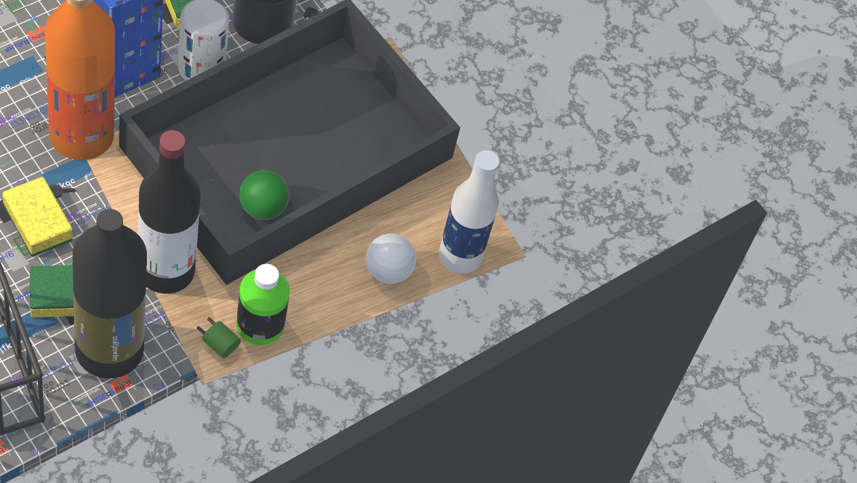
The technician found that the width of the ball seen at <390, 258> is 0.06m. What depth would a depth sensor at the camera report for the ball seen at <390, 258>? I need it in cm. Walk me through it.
Real size = 6.0 cm (as stated)
Edges: (373, 275), (408, 241)
Size in the image = sqrt((408 - 373)^2 + (275 - 241)^2) = 49 px
Focal length ≈ 2050 px
Distance from the camera = focal length * real size / size in the image = 2050 * 6.0 / 49 = 251.0 cm
